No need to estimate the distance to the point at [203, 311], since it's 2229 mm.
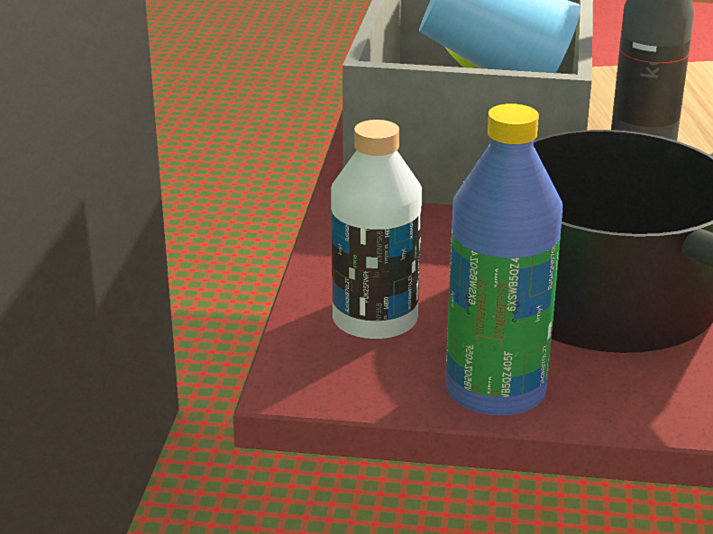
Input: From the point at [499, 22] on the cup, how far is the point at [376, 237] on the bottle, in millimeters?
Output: roughly 274 mm
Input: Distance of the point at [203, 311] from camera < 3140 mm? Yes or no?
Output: yes
